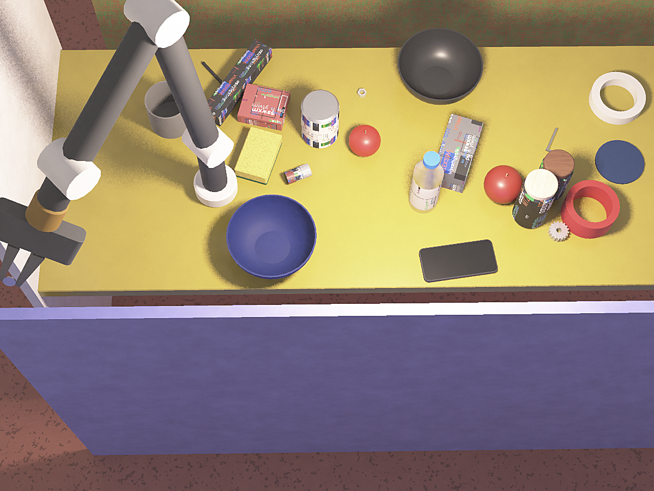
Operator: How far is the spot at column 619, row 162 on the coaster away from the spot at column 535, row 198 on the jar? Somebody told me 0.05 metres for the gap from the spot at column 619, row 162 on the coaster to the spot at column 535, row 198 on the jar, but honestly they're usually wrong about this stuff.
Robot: 0.27 metres
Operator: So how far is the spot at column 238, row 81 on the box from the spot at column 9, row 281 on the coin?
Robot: 0.66 metres
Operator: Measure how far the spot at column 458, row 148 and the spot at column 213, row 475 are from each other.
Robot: 1.06 metres
